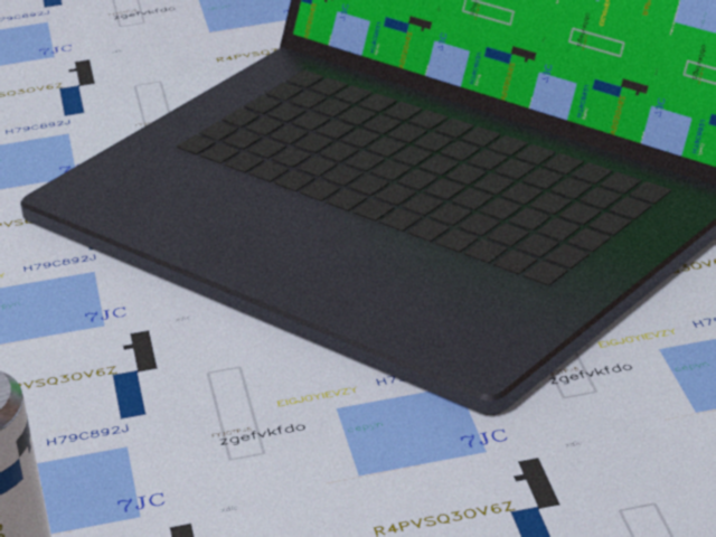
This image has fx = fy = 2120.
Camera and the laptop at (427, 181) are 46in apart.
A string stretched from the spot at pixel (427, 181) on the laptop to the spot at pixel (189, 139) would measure 6in.
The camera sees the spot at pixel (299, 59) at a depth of 52in.
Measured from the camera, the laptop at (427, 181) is 46in away.
